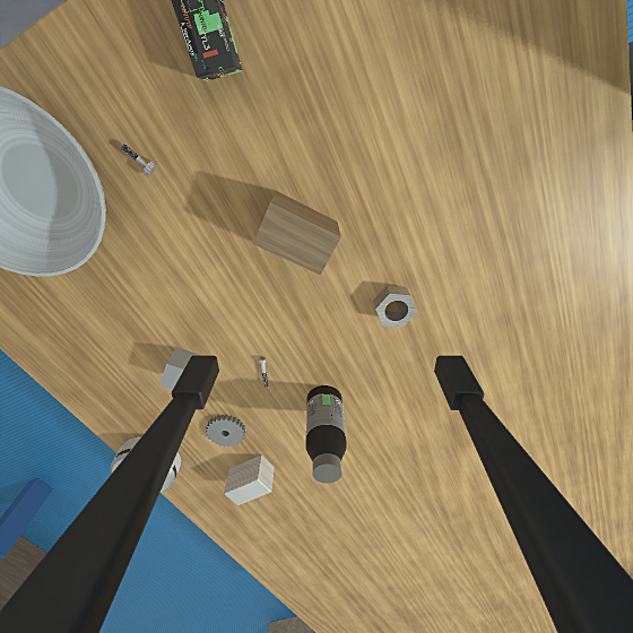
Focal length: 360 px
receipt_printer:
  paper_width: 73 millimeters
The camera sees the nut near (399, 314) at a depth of 390 millimeters.
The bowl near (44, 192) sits 331 millimeters from the camera.
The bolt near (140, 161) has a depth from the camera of 313 millimeters.
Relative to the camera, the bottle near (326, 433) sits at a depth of 382 millimeters.
